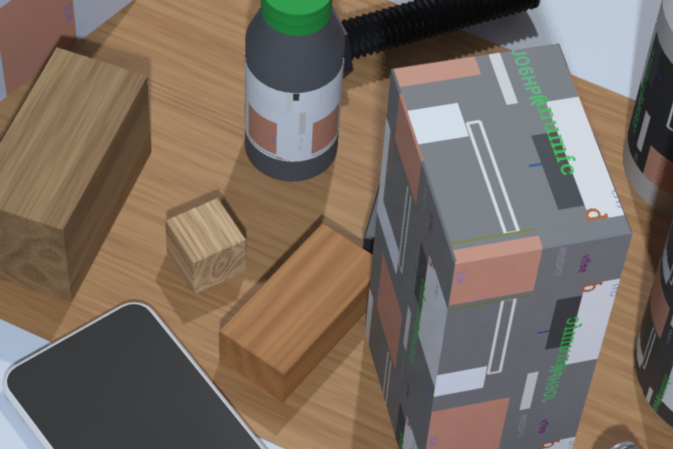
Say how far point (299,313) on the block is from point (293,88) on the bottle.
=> 9.7 centimeters
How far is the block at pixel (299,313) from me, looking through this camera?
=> 84.4 centimeters
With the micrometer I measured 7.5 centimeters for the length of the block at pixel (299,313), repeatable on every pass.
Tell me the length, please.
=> 7.5 centimeters
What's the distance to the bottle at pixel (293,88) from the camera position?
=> 85.8 centimeters
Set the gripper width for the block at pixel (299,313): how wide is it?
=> 4 centimeters
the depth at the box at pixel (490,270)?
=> 68.7 centimeters
